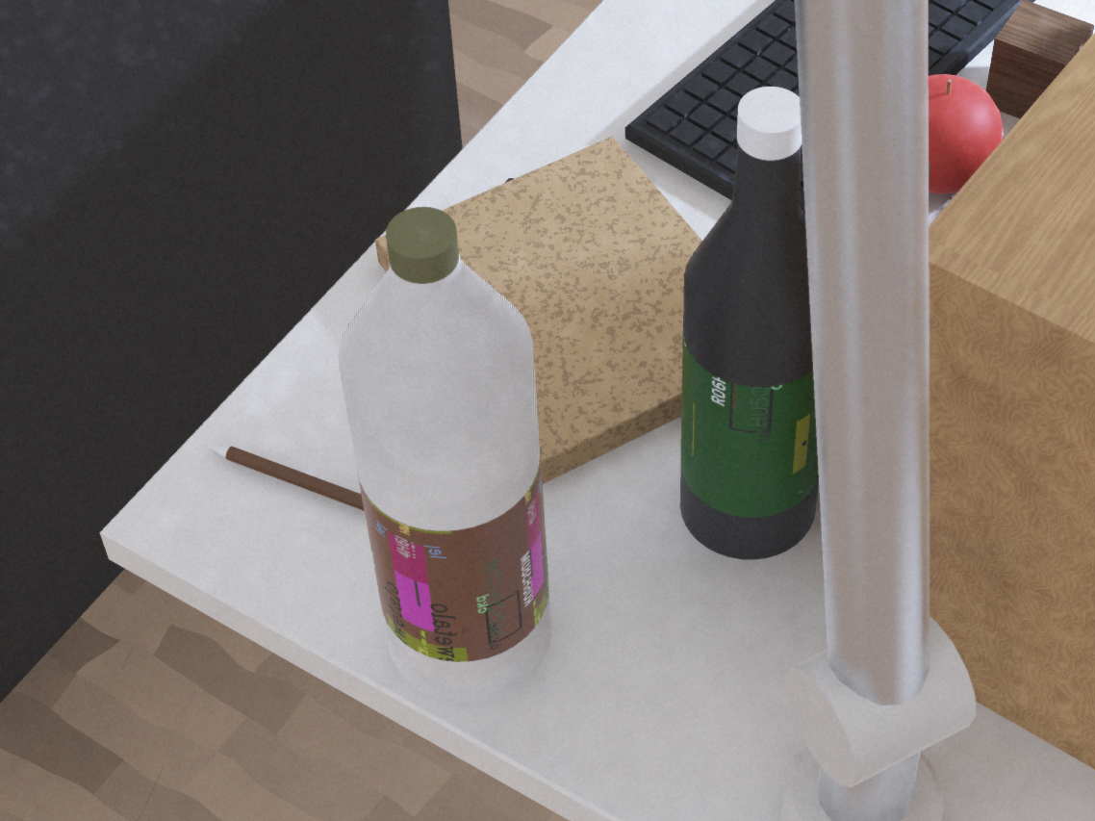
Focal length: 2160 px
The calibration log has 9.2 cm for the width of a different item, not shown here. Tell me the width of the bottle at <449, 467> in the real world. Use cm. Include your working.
Depth: about 99.9 cm
Edge pixels: (357, 470), (538, 438)
Size in pixels = sqrt((538 - 357)^2 + (470 - 438)^2) = 184 px
Actual size = depth * size in pixels / focal length = 99.9 * 184 / 2160 = 8.5 cm
